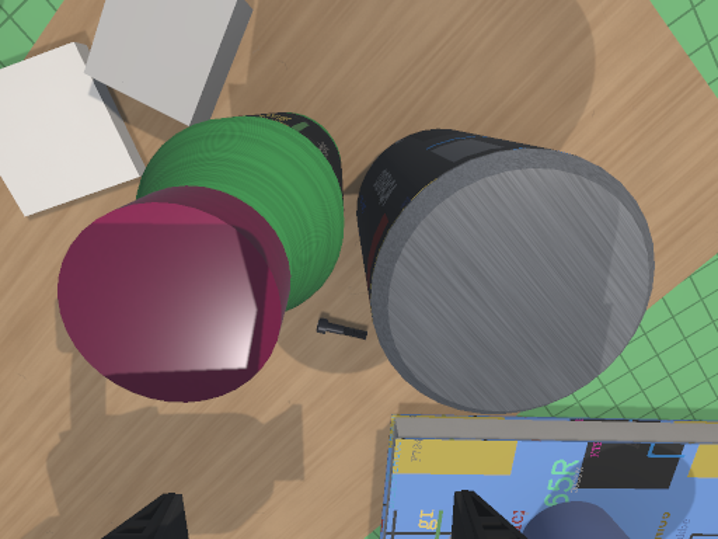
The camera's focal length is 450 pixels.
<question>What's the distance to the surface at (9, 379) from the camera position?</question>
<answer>roughly 9.4 in</answer>
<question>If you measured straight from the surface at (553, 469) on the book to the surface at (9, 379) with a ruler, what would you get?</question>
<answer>roughly 11.6 in</answer>
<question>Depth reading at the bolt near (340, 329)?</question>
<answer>roughly 9.1 in</answer>
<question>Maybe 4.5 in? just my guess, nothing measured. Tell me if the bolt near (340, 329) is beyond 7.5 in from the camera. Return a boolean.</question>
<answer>true</answer>
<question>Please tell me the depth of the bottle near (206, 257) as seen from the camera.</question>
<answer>roughly 2.4 in</answer>
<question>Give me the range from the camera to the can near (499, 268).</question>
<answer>roughly 4.4 in</answer>
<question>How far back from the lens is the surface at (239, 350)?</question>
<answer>roughly 2.6 in</answer>
